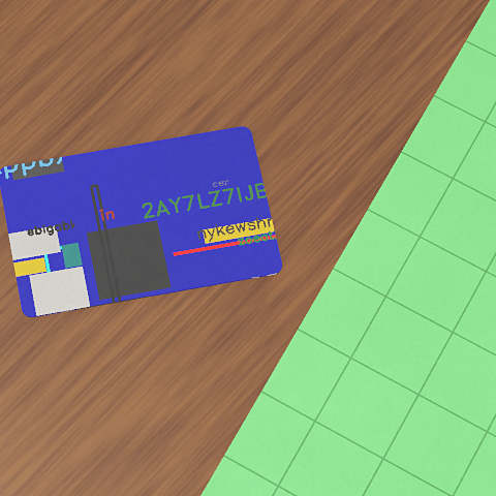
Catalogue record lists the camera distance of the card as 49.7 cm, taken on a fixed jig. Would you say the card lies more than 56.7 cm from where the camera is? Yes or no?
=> No.
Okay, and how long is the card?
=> 7 cm.
